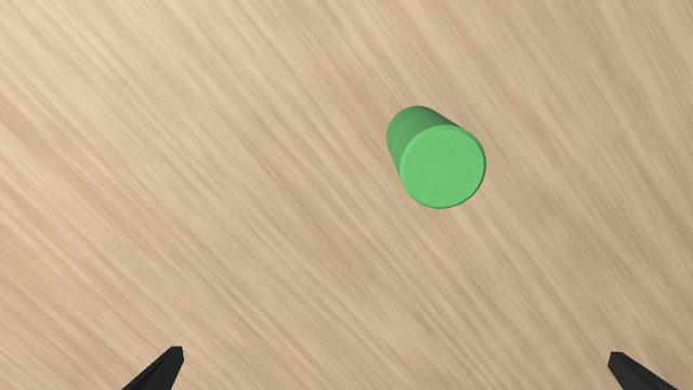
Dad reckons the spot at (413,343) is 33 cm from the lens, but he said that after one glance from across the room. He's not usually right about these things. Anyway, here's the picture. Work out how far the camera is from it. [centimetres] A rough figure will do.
Around 23 cm.
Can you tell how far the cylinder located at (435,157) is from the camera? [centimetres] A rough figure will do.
About 13 cm.
